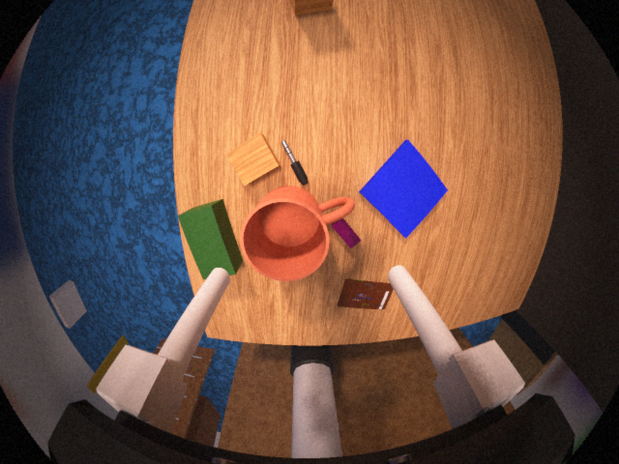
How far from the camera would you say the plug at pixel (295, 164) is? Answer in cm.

approx. 24.3 centimetres

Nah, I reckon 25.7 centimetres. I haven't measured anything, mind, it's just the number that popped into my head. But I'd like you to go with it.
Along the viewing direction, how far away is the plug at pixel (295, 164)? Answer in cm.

approx. 24.3 centimetres

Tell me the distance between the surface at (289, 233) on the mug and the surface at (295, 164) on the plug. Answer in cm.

approx. 8.9 centimetres

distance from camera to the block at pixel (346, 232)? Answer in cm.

approx. 27.2 centimetres

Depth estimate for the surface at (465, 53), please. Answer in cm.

approx. 19 centimetres

